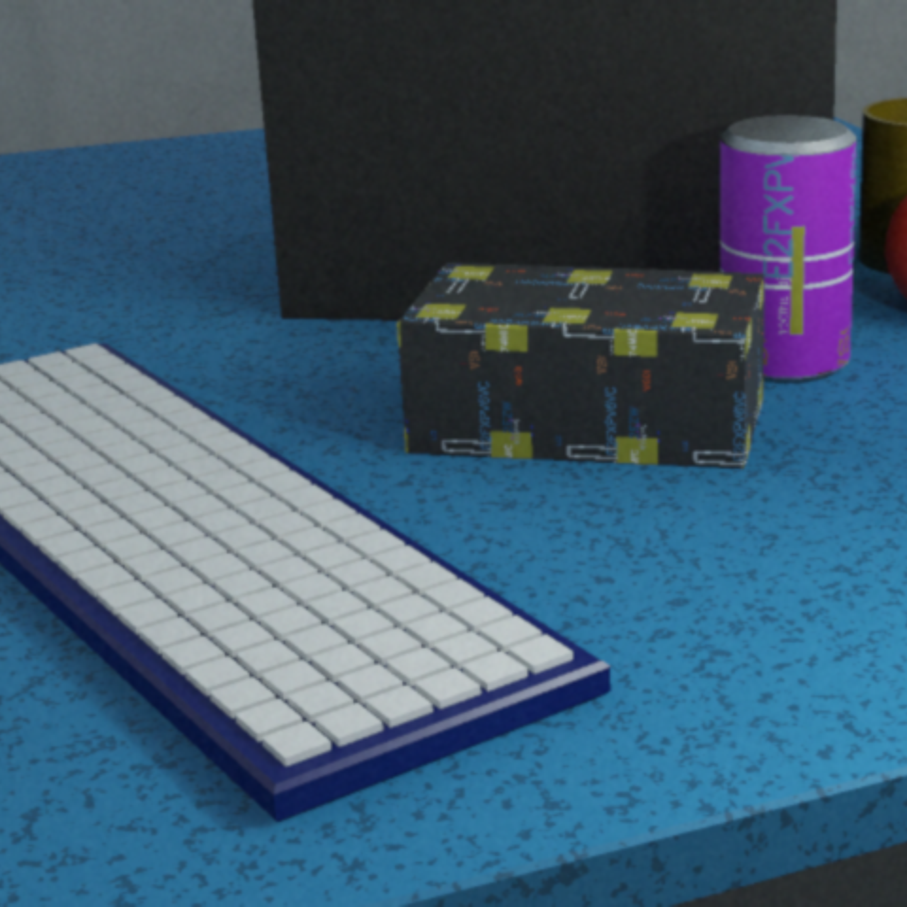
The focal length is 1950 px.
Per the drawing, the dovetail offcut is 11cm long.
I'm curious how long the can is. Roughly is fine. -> 13cm
